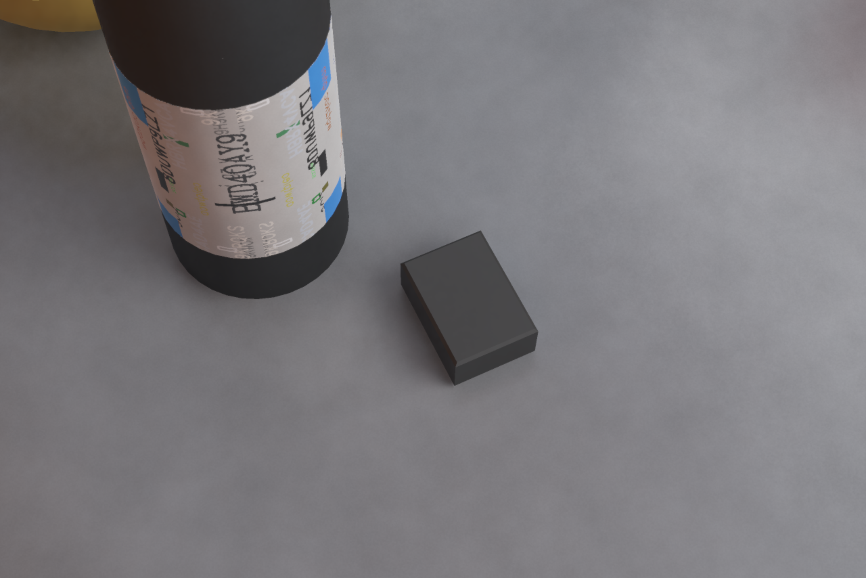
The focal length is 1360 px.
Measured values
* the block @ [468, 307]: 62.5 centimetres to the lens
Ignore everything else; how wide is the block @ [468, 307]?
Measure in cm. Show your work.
Depth = 62.5 cm (your figure)
Edges: (425, 329), (511, 284)
Size in pixels = sqrt((511 - 425)**2 + (329 - 284)**2) = 97 px
Physical size = depth * size in pixels / focal length = 62.5 * 97 / 1360 = 4.5 cm
